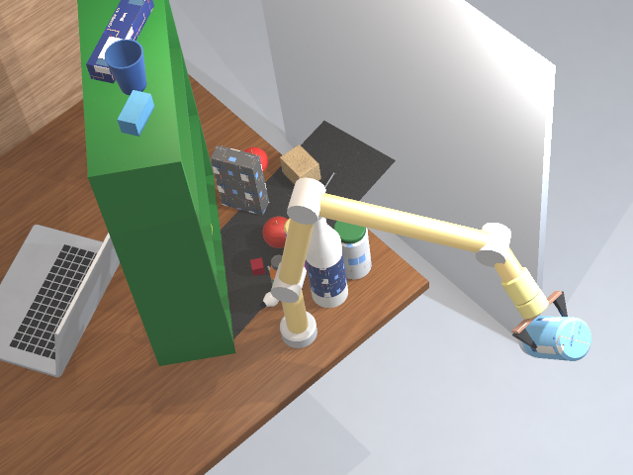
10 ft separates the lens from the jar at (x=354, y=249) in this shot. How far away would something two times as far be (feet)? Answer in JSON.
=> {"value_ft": 20}
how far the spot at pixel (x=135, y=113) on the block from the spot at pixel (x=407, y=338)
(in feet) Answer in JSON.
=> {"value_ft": 5}
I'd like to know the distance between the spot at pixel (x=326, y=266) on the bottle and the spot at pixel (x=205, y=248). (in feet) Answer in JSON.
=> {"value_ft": 1}
